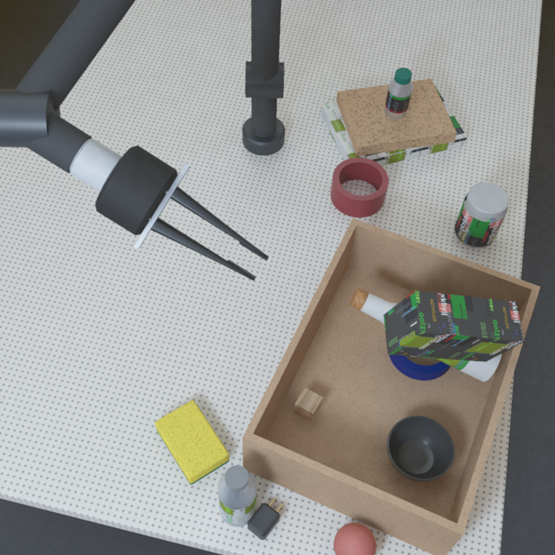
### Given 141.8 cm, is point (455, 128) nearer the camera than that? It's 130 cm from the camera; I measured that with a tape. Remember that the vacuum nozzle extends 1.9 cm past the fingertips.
yes

